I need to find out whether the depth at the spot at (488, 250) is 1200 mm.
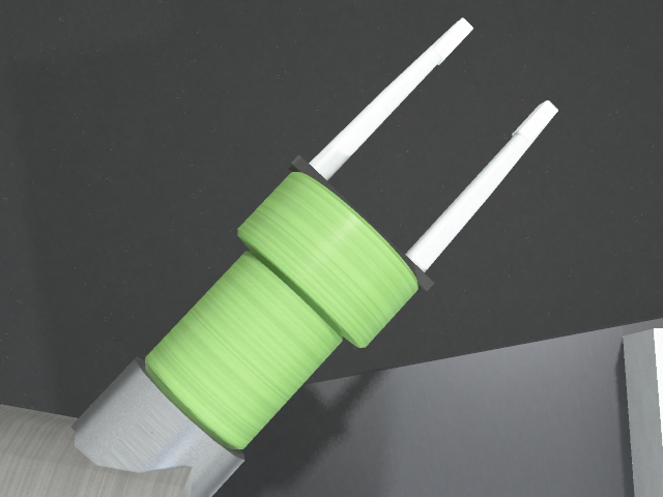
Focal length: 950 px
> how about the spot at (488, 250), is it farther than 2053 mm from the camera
no
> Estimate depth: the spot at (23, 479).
393 mm
